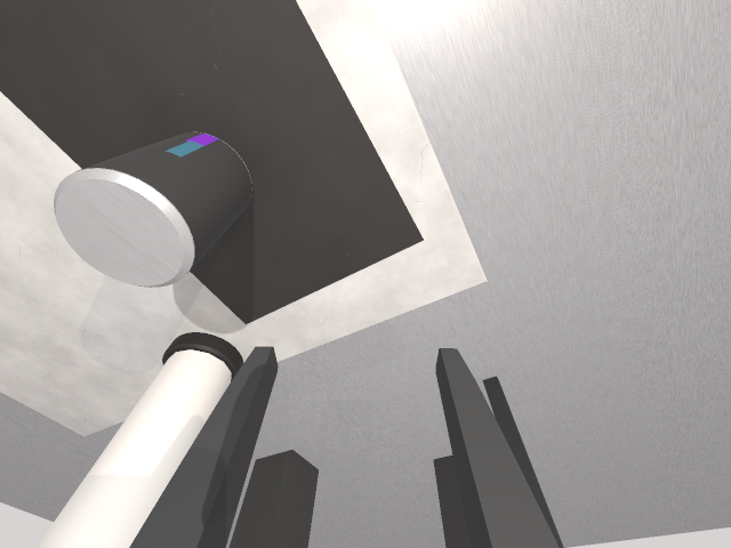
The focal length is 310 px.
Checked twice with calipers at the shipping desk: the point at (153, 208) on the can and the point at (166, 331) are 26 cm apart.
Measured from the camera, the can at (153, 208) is 16.1 cm away.
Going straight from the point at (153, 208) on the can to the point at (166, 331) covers 26 cm.
